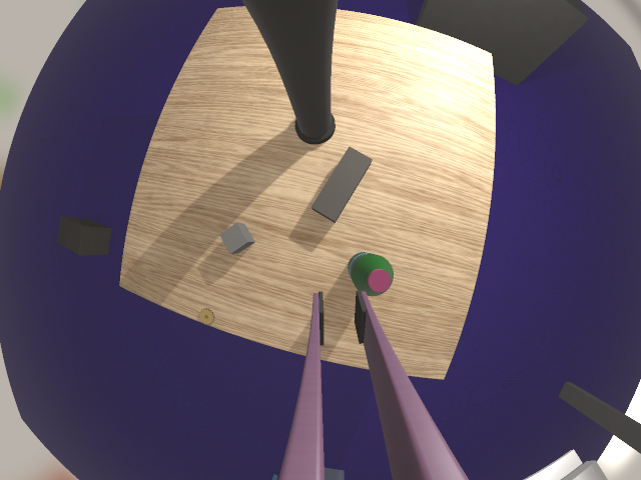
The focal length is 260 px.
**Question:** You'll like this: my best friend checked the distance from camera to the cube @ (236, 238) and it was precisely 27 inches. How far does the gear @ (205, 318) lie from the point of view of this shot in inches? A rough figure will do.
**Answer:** 29 inches

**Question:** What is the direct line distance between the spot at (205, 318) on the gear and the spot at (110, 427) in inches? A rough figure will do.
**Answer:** 128 inches

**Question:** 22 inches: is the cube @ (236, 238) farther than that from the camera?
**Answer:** yes

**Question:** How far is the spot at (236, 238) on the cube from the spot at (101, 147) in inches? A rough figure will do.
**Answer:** 101 inches

